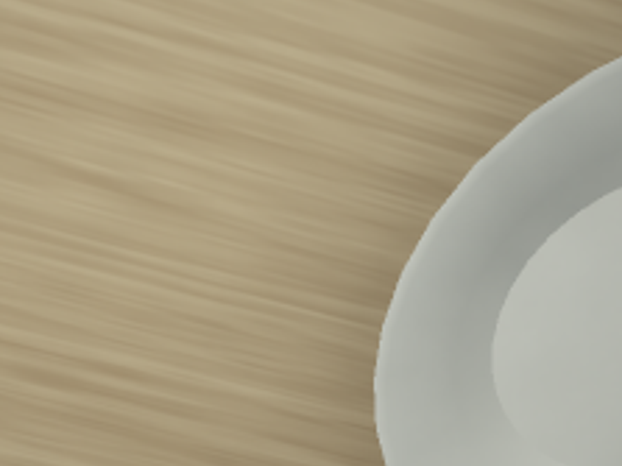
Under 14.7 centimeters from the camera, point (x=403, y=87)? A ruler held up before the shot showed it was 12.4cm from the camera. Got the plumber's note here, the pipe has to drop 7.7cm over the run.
yes
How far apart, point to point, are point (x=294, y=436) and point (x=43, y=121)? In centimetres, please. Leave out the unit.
8.5
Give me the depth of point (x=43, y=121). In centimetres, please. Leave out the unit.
11.6
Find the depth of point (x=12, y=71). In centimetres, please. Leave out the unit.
11.3
